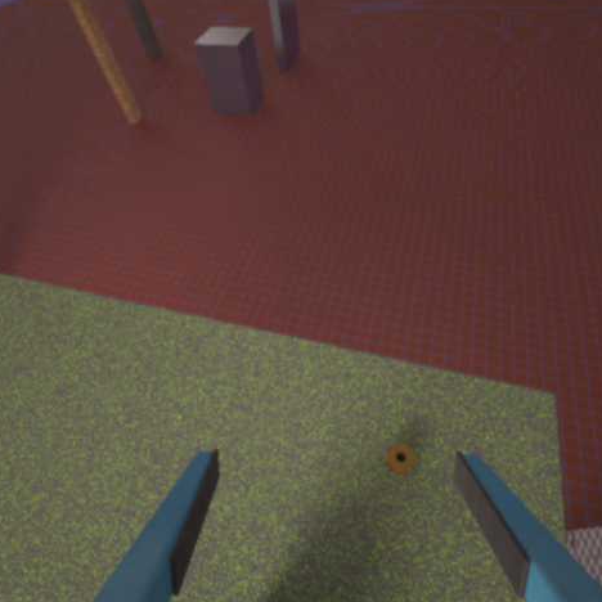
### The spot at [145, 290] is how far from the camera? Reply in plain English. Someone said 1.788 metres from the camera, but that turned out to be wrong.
Somewhere near 1.462 metres.

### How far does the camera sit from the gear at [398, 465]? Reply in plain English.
0.313 metres from the camera.

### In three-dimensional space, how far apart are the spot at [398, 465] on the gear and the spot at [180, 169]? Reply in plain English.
roughly 1.932 metres

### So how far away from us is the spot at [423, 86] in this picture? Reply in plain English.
About 2.15 metres from the camera.

